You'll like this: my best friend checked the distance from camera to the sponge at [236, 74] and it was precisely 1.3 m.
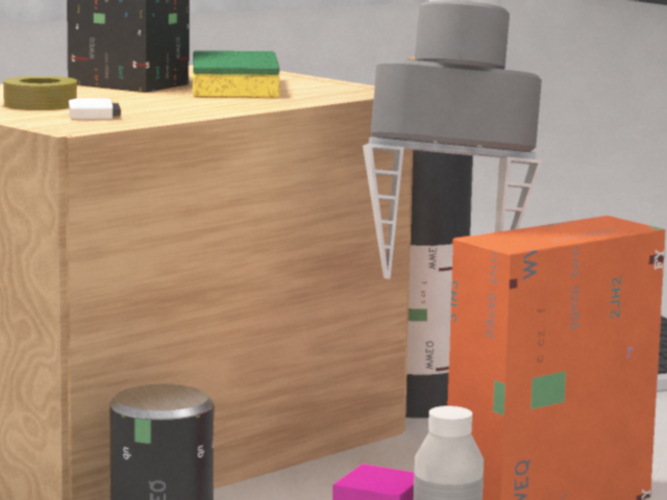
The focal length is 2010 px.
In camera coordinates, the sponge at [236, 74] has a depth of 1.3 m.
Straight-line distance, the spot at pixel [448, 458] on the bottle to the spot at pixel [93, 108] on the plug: 0.3 m.
